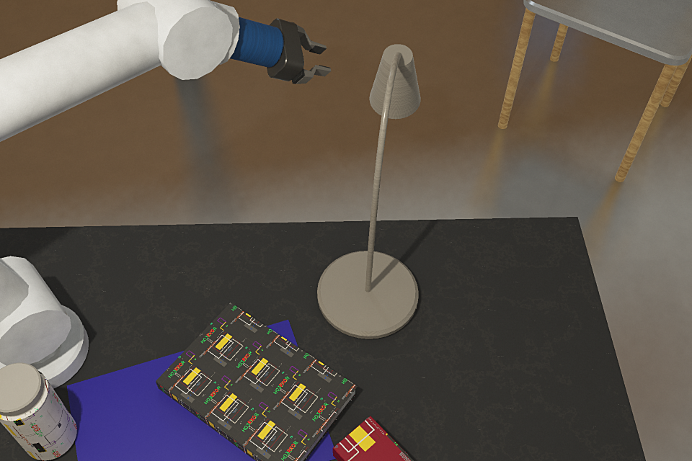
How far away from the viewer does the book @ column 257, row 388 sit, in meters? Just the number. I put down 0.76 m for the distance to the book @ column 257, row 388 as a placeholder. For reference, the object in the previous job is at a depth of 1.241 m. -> 1.031
